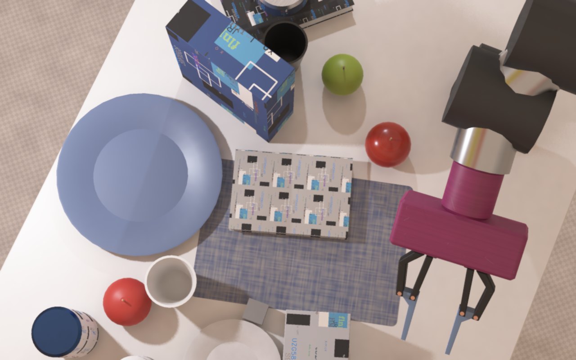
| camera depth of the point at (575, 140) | 139.5 cm |
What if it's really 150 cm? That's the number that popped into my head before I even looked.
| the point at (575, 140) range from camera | 139.5 cm |
